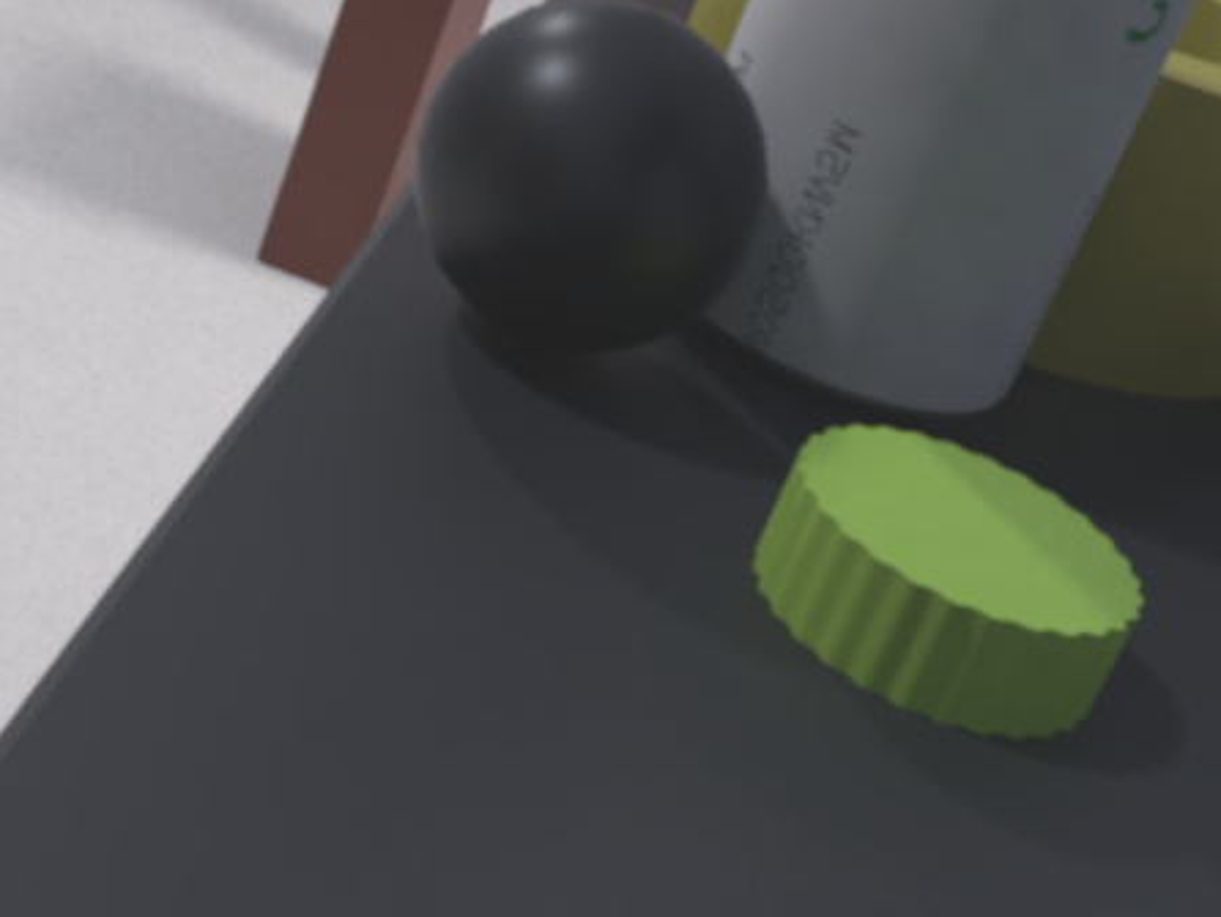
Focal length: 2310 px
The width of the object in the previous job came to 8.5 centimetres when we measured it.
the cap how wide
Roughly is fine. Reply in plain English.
I'd say 4 centimetres.
